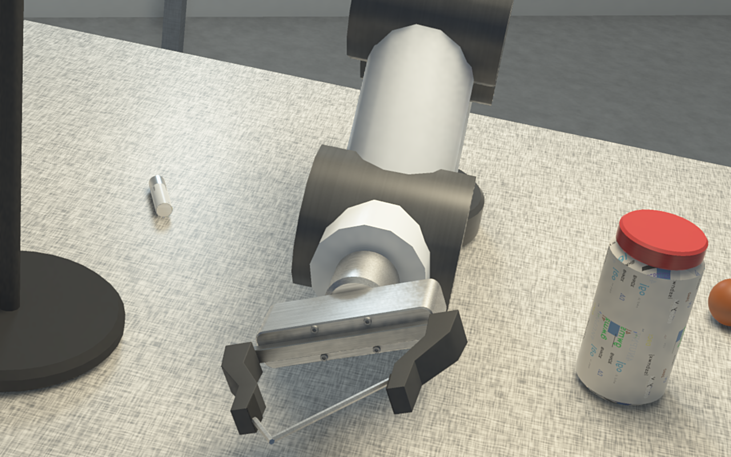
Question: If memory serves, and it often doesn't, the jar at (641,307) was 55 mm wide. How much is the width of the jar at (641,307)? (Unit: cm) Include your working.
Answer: Distance from the camera ≈ 88.5 cm
Opposite edges: (595, 293), (687, 322)
Size in the image = √((687 − 595)² + (322 − 293)²) = 96 px
Focal length ≈ 1240 px
Actual size = distance from the camera × size in the image ÷ focal length = 88.5 × 96 ÷ 1240 = 6.9 cm
